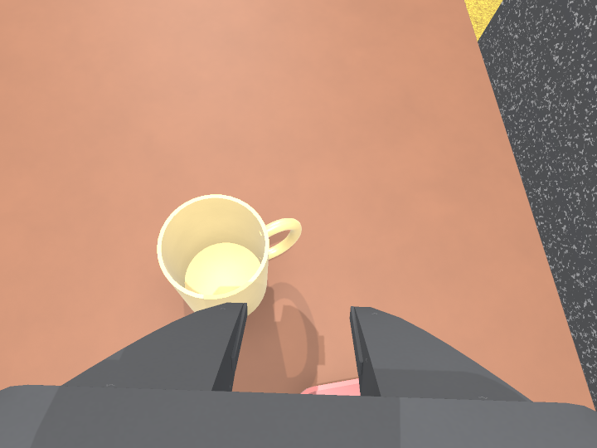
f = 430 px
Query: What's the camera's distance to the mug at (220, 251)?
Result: 42.9 centimetres
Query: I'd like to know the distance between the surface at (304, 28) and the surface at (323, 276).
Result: 33.2 centimetres
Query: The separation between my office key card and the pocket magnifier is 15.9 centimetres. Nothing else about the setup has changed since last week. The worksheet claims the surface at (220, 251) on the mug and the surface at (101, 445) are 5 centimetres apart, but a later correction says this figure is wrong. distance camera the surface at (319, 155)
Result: 48.5 centimetres
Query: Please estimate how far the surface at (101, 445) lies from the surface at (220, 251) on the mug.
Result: 38.4 centimetres
